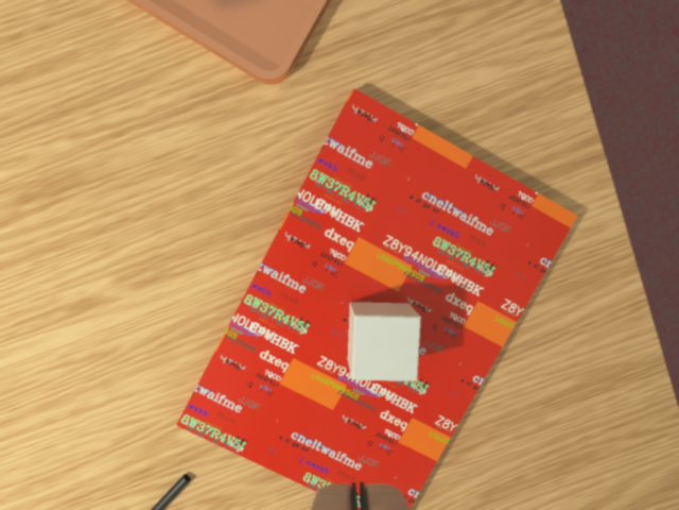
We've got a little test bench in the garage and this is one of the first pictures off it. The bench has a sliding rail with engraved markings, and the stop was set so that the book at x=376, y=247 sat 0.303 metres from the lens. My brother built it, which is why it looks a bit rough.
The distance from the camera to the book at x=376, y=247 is 0.303 metres.
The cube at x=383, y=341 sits 0.27 metres from the camera.
